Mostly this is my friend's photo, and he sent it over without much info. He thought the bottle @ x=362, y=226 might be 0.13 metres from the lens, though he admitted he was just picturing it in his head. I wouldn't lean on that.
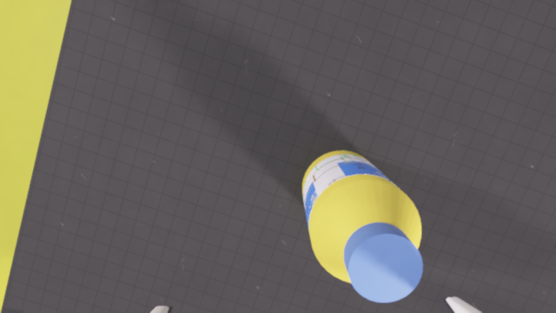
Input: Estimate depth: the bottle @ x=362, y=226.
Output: 0.163 metres
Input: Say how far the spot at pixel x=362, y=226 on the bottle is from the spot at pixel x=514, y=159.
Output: 0.168 metres
